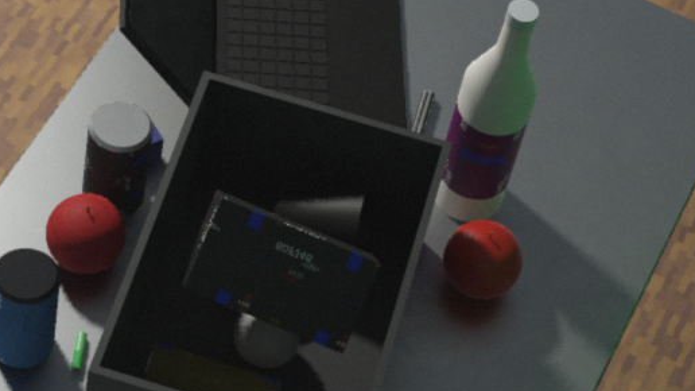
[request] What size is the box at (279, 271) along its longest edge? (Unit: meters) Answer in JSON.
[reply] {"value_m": 0.17}
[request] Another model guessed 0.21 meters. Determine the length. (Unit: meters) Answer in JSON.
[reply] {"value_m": 0.17}
